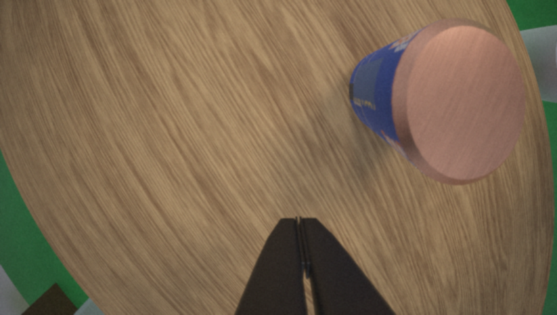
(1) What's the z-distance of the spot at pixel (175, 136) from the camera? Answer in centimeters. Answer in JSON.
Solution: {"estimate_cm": 22.5}
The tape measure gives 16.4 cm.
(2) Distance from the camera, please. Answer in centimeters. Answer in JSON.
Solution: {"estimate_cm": 16.4}
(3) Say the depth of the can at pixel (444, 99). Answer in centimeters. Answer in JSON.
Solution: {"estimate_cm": 5.6}
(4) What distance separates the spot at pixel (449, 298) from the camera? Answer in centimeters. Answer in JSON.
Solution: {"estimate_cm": 17.5}
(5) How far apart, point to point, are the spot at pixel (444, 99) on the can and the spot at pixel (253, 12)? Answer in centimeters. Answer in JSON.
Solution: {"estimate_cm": 12.1}
